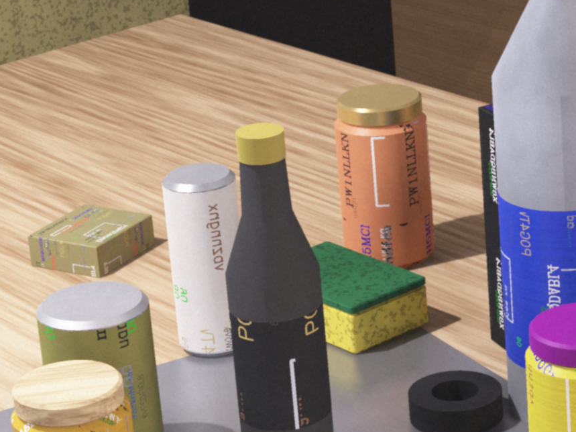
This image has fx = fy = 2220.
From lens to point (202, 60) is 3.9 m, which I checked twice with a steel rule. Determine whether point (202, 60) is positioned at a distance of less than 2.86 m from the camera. no
